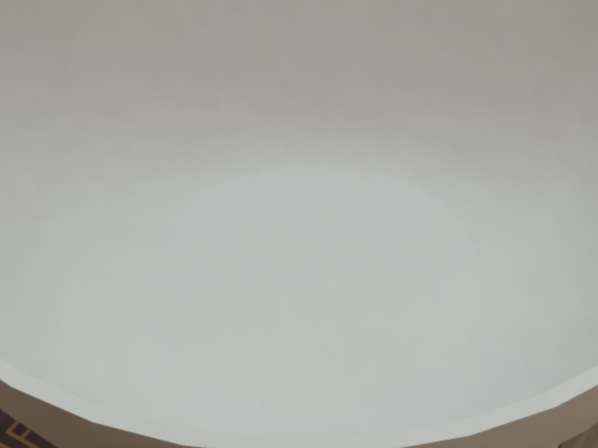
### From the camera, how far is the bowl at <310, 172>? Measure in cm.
39.8 centimetres.

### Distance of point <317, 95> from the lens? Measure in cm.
40.7 centimetres.

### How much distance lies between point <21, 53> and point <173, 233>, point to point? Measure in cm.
4.5 centimetres.

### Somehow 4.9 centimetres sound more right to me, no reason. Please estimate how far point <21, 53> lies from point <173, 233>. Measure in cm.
4.5 centimetres.

